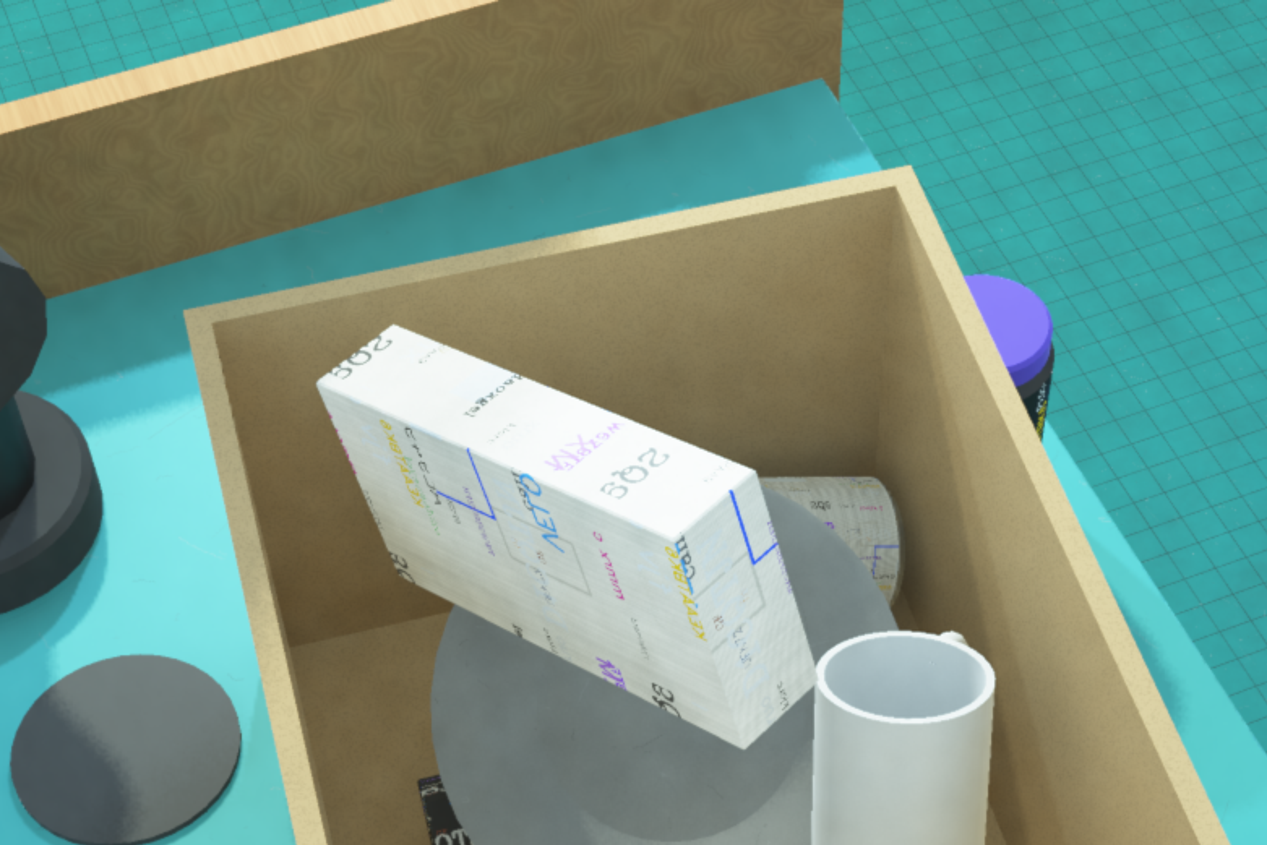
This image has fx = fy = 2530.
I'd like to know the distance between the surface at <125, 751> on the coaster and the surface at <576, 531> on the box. approx. 35.2cm
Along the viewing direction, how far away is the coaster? approx. 112.4cm
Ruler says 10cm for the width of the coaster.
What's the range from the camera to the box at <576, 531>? approx. 86.2cm
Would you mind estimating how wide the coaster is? 10cm
